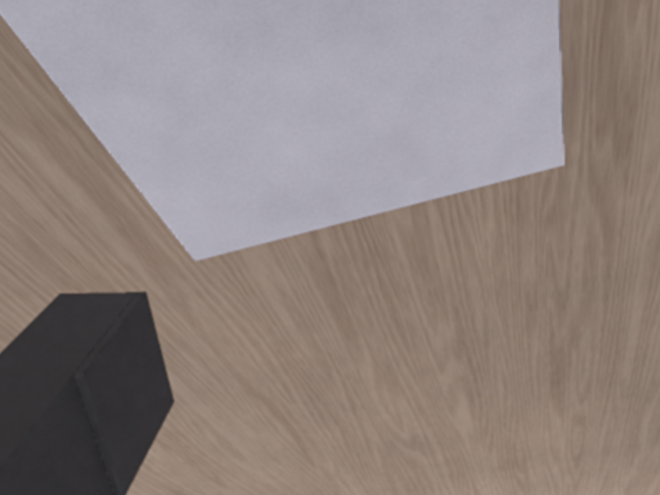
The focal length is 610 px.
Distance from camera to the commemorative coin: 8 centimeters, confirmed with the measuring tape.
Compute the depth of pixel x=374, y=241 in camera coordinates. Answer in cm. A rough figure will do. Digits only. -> 24
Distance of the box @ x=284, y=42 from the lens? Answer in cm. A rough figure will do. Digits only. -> 15
